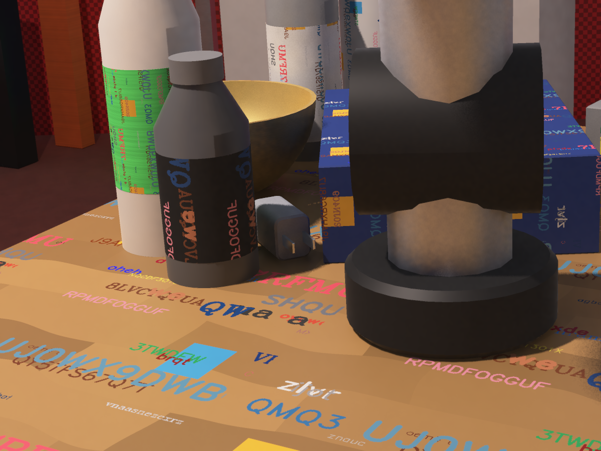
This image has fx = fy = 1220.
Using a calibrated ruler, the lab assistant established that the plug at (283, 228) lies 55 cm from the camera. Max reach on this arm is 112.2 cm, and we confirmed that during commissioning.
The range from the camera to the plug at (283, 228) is 55 cm.
